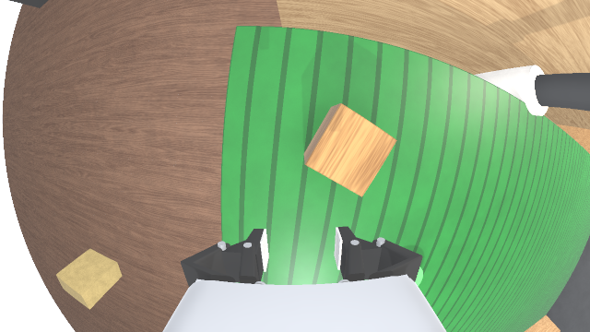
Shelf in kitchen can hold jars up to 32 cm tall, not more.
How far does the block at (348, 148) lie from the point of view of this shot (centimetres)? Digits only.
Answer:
17.3
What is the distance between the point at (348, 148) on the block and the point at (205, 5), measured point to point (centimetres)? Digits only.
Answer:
106.8
